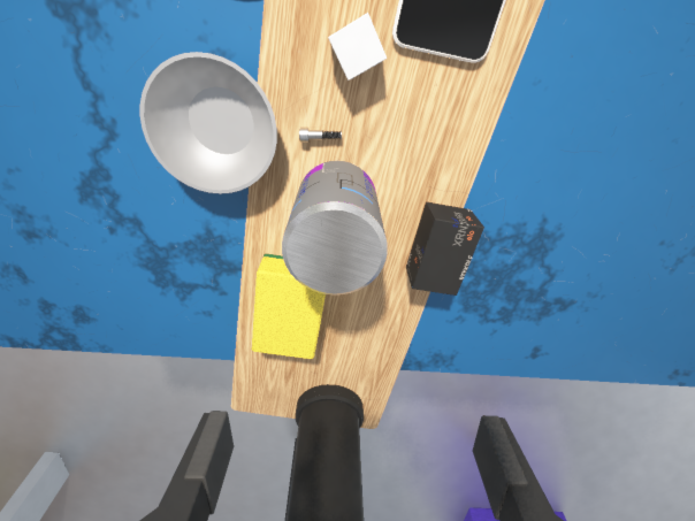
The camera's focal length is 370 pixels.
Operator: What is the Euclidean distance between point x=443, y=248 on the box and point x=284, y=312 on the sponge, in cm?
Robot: About 16.7 cm
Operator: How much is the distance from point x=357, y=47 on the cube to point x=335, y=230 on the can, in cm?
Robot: About 13.3 cm
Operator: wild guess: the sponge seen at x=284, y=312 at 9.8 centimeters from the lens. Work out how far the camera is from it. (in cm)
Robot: About 37.1 cm
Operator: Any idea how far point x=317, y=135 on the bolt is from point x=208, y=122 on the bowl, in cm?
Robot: About 9.3 cm
